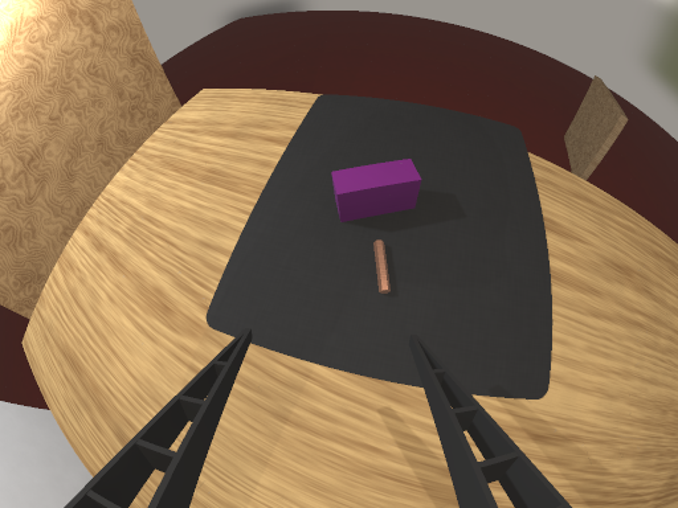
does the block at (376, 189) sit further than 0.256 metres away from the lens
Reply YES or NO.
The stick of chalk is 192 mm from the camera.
NO
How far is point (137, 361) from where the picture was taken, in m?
0.181
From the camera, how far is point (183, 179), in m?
0.276
